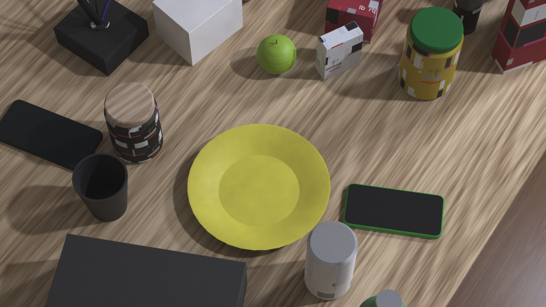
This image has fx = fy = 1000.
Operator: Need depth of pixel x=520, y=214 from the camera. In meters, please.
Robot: 2.3 meters
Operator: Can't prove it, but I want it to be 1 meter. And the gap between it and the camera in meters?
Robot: 2.3 meters
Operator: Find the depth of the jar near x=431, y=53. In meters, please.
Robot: 1.4 meters
